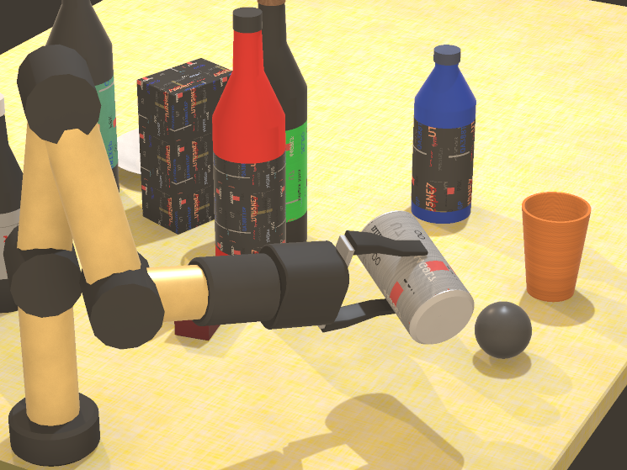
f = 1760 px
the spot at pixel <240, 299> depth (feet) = 4.9
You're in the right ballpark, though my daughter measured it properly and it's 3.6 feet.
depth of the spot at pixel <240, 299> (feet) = 3.6
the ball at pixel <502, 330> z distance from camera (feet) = 4.1
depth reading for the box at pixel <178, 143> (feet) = 4.6
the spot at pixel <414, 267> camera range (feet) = 3.8
